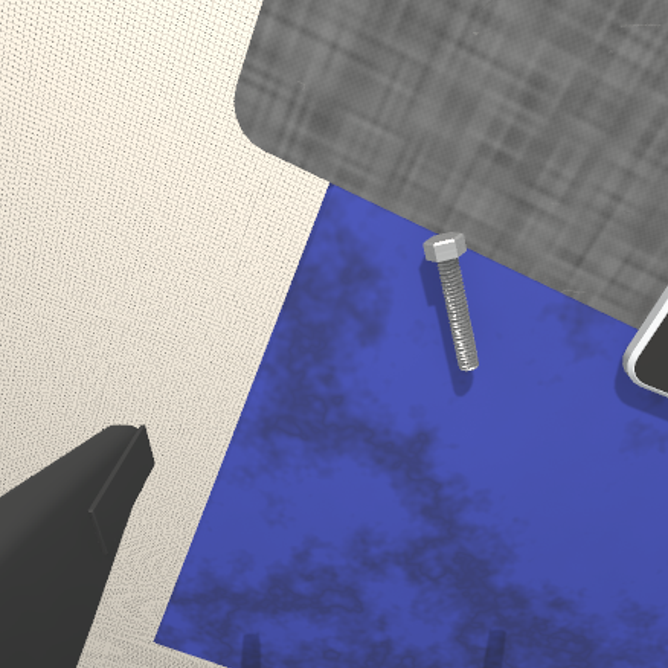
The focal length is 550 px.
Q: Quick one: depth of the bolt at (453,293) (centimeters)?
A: 19.5 centimeters
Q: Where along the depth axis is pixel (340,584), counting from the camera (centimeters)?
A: 26.8 centimeters
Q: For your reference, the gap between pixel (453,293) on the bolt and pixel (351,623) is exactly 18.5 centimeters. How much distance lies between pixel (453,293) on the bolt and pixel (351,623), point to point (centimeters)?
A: 18.5 centimeters
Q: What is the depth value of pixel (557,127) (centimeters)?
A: 18 centimeters
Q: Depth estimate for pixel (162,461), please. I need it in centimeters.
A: 125.6 centimeters
